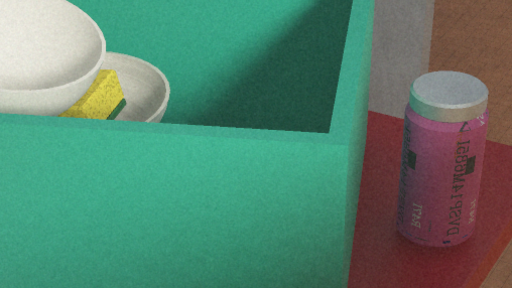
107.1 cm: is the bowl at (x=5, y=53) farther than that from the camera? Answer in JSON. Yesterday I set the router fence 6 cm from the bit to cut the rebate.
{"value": false}
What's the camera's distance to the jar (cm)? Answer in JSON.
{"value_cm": 82.2}
